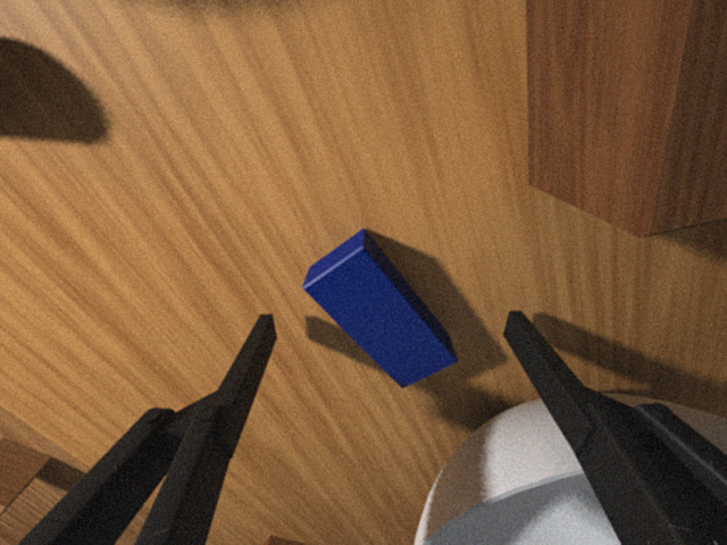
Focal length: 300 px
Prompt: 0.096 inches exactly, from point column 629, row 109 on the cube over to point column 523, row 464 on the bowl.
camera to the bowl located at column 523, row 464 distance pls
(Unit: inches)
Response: The bowl located at column 523, row 464 sits about 4 inches away.

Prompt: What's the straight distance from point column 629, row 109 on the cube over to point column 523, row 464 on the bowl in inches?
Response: Roughly 4 inches. The 0.096 inches figure must have the wrong number or unit.

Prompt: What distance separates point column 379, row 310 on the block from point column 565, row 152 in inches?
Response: The distance is about 3 inches.

